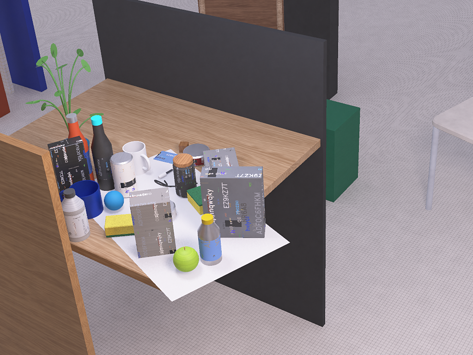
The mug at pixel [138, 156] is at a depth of 7.6 feet.
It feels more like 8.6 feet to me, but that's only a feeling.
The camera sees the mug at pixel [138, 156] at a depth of 7.6 feet.
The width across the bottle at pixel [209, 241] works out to 0.2 feet.
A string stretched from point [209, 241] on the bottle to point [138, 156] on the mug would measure 1.6 feet.
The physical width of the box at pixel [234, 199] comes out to 0.5 feet.
